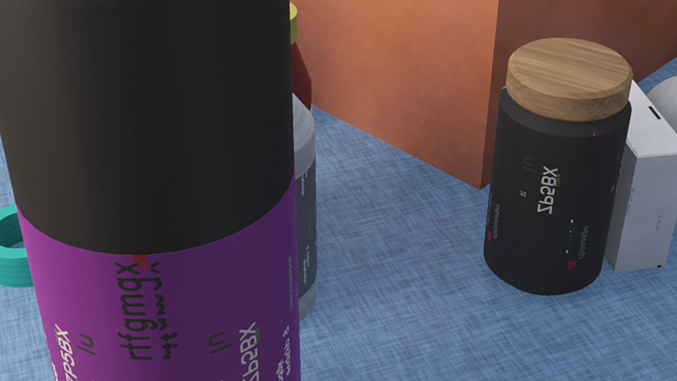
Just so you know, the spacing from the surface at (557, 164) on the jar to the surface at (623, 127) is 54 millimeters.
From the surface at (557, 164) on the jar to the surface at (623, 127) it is 54 millimeters.
